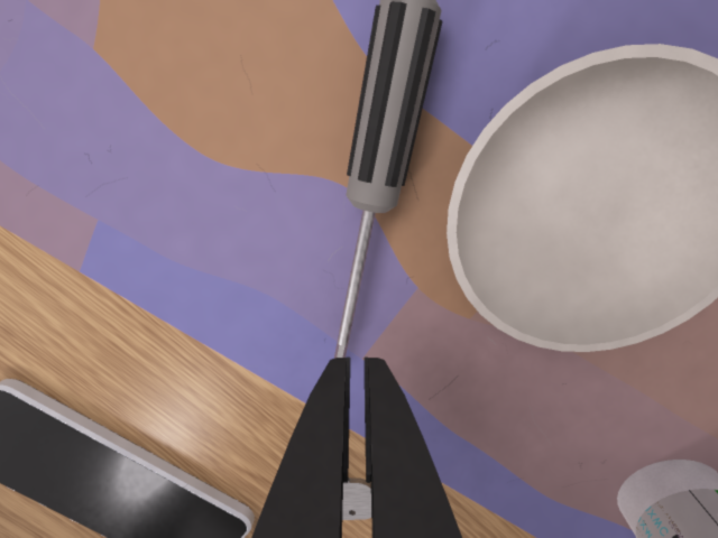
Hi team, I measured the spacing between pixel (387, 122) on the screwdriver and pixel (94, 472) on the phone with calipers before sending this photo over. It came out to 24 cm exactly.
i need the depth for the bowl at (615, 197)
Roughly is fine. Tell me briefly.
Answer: 13 cm.
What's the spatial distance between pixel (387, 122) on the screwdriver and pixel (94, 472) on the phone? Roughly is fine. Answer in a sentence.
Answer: I get 24 cm.
